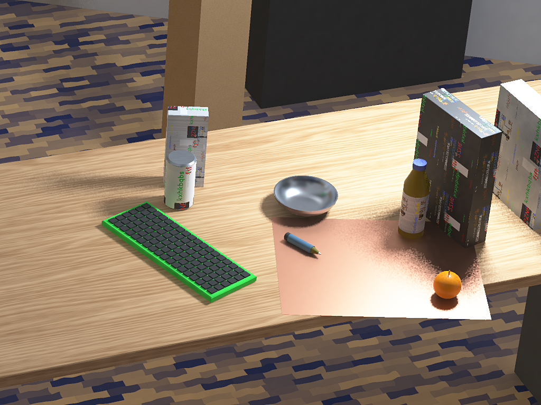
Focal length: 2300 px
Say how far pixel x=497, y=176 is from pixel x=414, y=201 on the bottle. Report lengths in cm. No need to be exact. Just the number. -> 29
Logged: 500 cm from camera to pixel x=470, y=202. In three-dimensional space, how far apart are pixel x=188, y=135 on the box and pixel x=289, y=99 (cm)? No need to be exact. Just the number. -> 224
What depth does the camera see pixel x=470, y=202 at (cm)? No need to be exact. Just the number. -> 500
